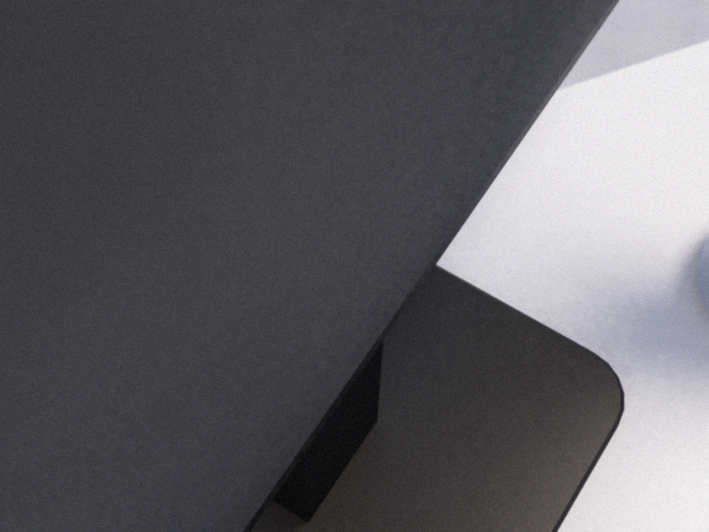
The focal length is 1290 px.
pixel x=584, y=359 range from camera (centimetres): 59
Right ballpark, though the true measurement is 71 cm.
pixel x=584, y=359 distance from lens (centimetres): 71
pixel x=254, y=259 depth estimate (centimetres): 35
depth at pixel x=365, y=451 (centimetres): 68
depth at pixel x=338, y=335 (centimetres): 47
